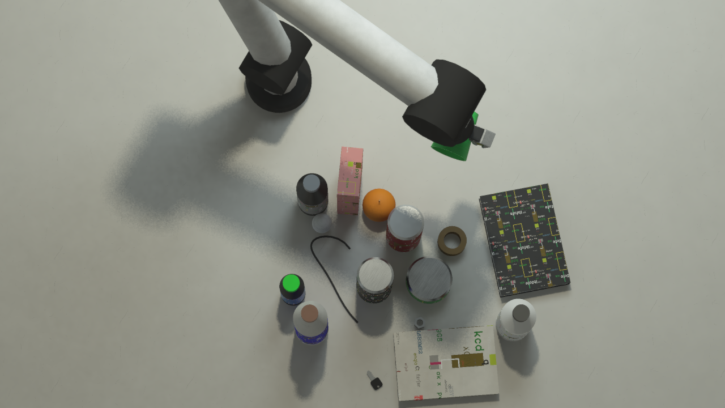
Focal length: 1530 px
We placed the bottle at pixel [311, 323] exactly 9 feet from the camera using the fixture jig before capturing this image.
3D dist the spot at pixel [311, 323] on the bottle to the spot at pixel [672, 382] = 2 feet.
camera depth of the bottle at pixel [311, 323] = 9 feet.
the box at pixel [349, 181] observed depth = 9 feet.
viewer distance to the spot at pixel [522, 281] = 10 feet.
